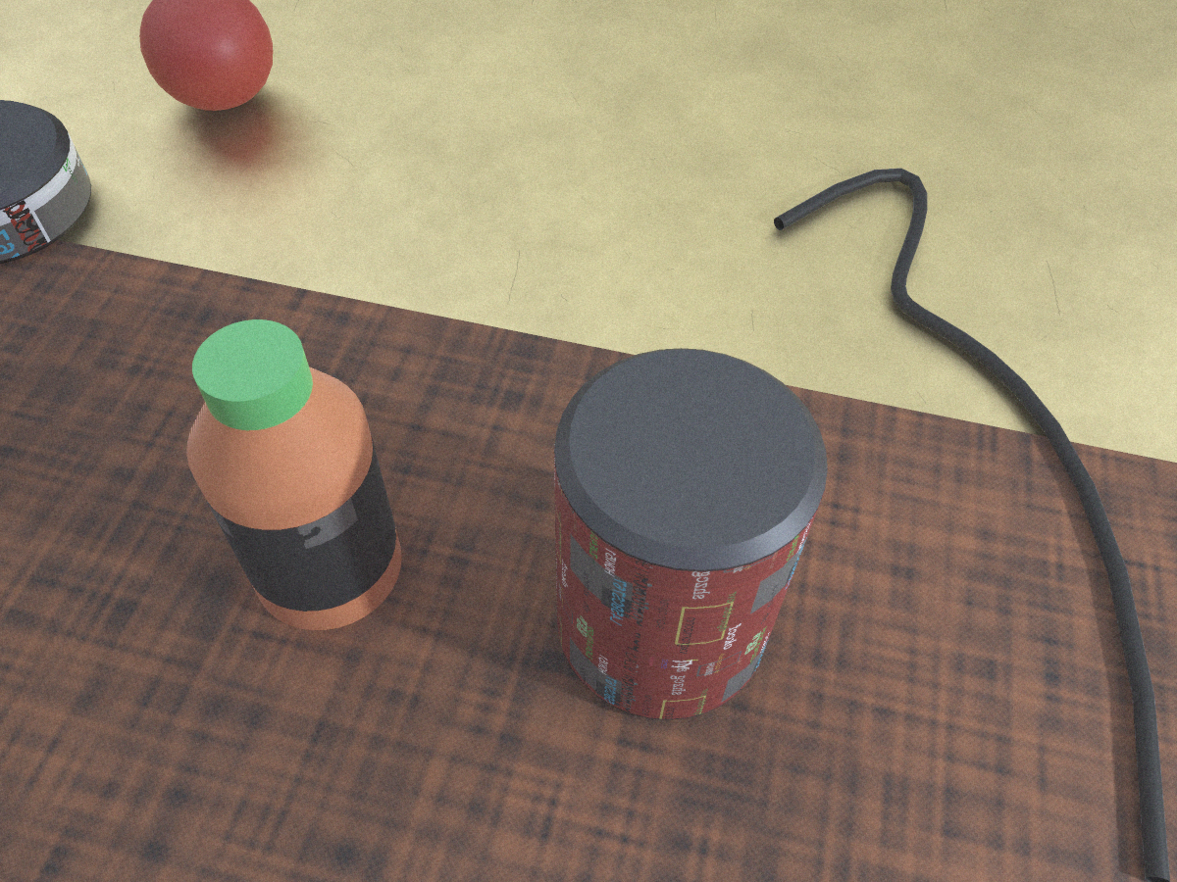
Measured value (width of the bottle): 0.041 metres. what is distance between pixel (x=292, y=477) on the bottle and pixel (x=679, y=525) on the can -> 0.091 metres
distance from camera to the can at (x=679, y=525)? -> 0.2 metres
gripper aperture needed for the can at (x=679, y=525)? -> 0.056 metres
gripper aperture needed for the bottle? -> 0.041 metres
